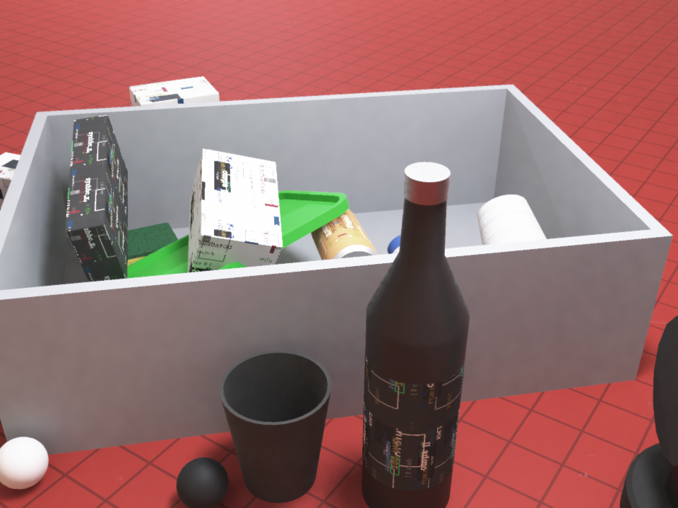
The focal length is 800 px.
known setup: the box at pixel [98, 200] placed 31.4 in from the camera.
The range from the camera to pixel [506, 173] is 42 in.
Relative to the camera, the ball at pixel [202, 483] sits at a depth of 25.2 in.
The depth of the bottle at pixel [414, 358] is 22.1 in.
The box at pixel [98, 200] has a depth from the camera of 31.4 in.
